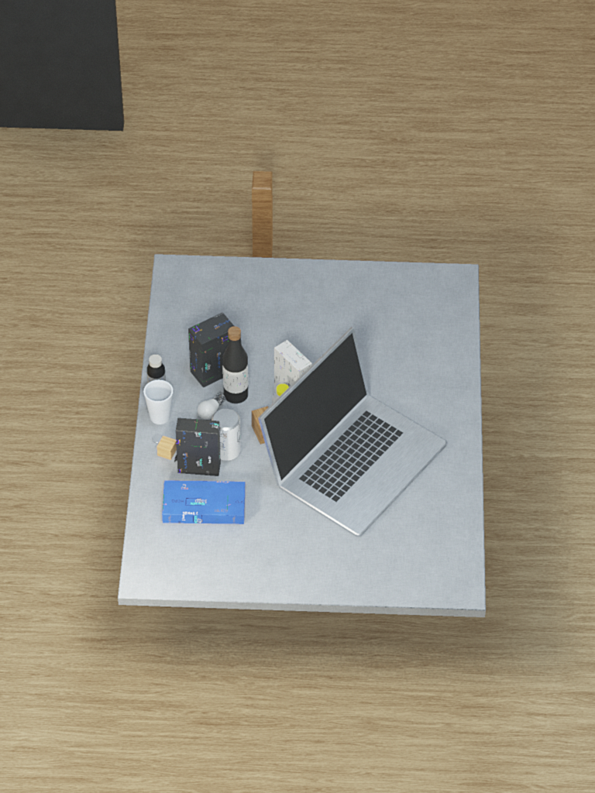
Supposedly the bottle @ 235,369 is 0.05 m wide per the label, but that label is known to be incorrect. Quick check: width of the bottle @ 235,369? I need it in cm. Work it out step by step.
Distance from the camera ≈ 531.1 cm
Edges: (222, 365), (247, 364)
Size in pixels = √((247 − 222)² + (365 − 364)²) = 25 px
Focal length ≈ 2240 px
True size = distance from the camera × size in pixels / focal length = 531.1 × 25 / 2240 = 5.9 cm
